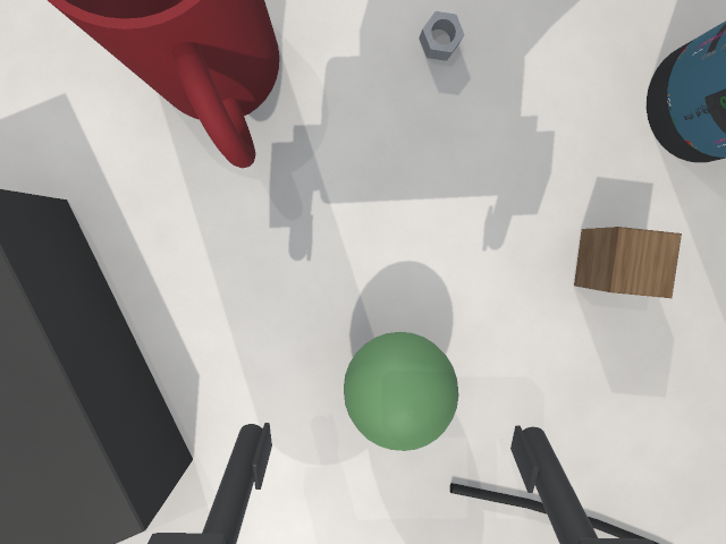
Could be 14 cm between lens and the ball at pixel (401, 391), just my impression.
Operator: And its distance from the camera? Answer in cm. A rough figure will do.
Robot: 18 cm.
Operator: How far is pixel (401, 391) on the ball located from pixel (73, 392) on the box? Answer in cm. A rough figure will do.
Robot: 13 cm.
